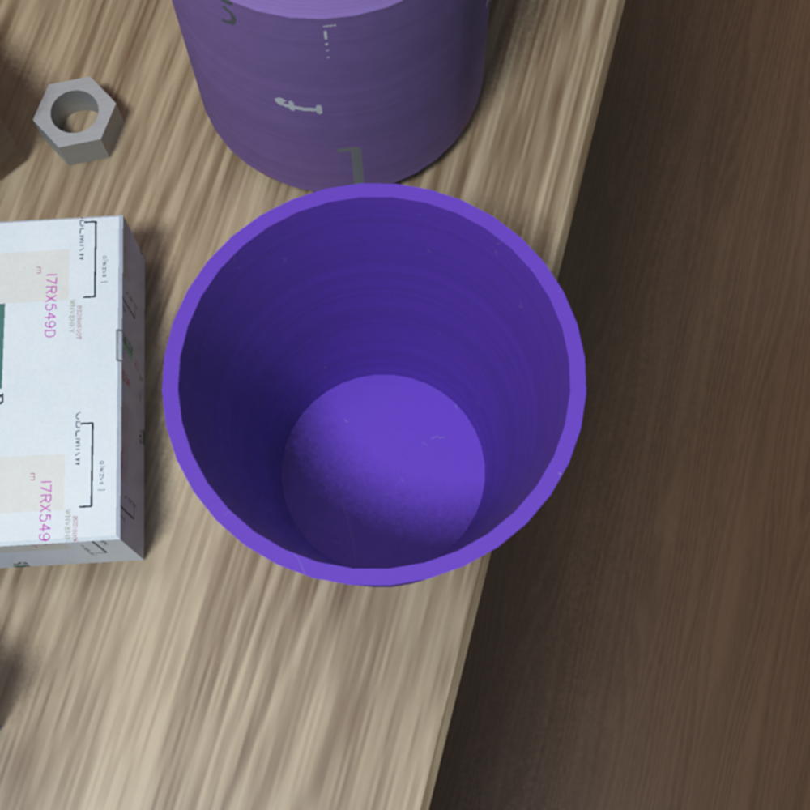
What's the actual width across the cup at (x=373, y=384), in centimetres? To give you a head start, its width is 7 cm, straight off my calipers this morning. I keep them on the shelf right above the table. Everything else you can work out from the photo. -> 7 centimetres.
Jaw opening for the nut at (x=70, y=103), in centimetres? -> 2.1 centimetres.
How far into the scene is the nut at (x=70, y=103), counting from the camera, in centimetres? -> 29.8 centimetres.
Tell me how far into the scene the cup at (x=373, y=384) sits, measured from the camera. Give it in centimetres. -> 27.7 centimetres.
